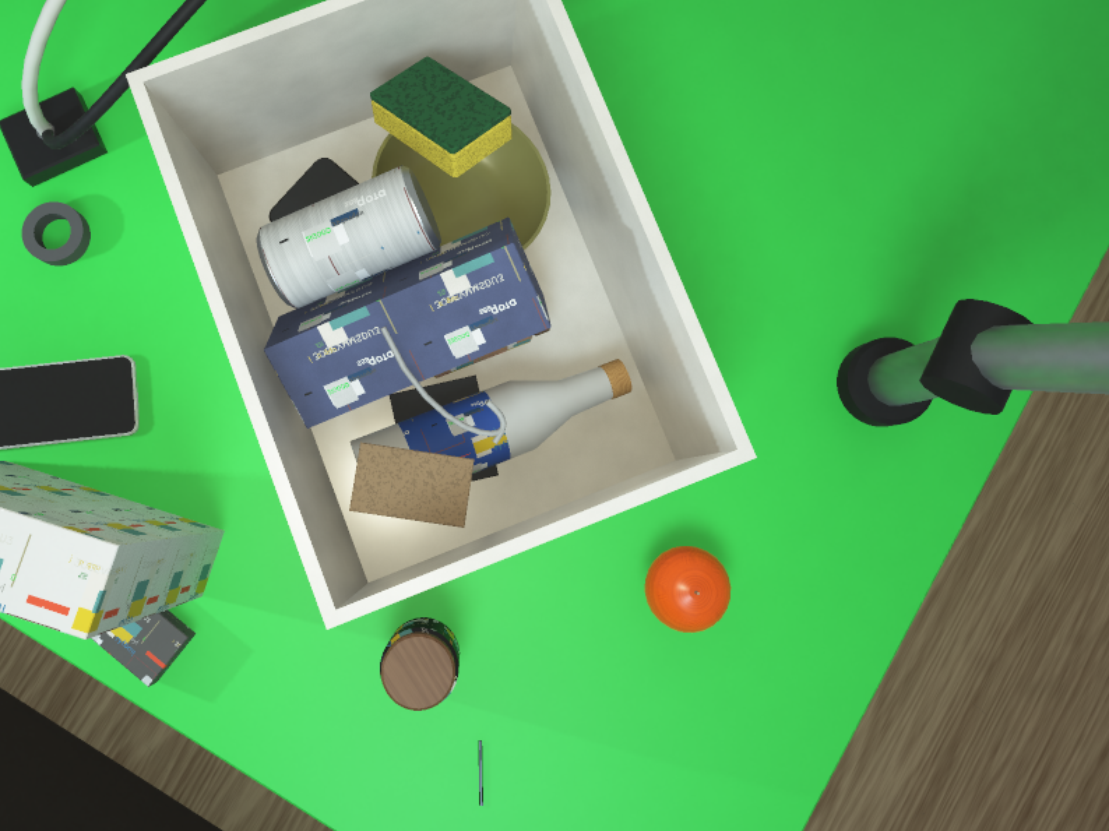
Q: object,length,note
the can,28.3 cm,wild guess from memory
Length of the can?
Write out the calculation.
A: Distance from the camera ≈ 75.9 cm
Endpoints: (266, 273), (427, 203)
Span in pixels = √((427 - 266)² + (273 - 203)²) = 176 px
Focal length ≈ 1070 px
Physical span = distance from the camera · span in pixels / focal length = 75.9 · 176 / 1070 = 12.5 cm
